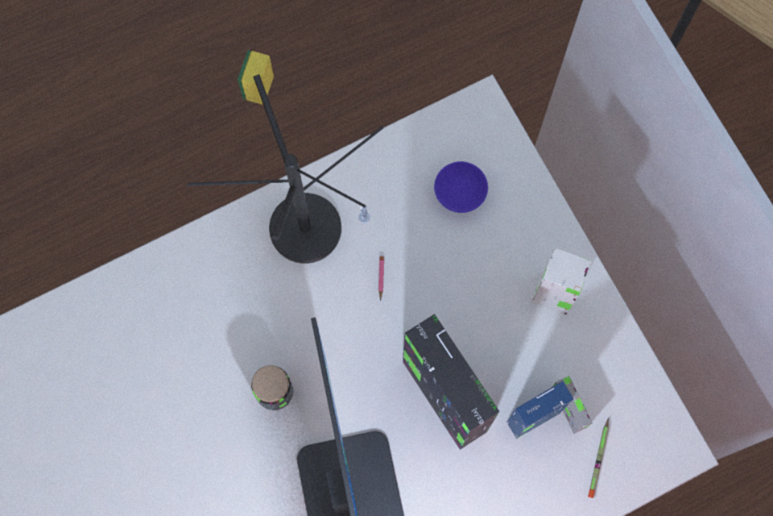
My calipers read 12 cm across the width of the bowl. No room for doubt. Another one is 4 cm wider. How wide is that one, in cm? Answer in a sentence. That would be 16 cm.
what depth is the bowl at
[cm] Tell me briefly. Depth: 291 cm.
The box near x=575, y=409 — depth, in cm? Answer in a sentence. The depth is 270 cm.
